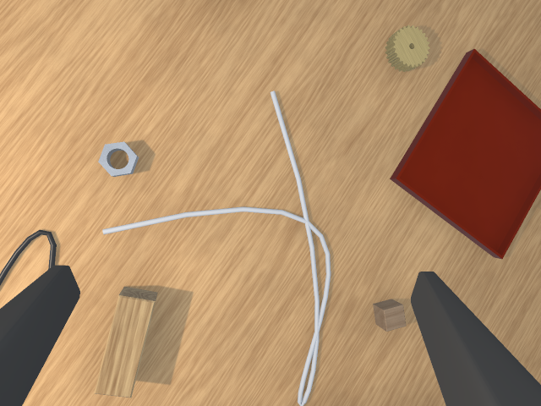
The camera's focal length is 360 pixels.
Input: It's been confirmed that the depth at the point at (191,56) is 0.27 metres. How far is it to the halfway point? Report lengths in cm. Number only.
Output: 13.5
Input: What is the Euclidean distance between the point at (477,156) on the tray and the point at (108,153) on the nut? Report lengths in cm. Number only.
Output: 30.7
